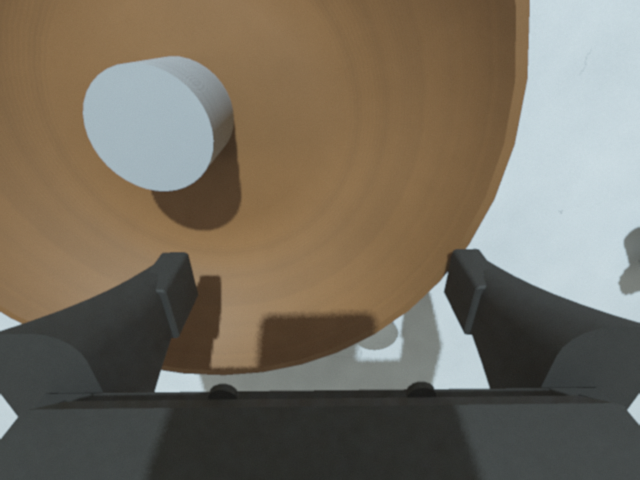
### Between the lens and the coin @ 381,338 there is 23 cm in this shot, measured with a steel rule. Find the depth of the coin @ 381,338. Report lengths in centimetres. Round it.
23

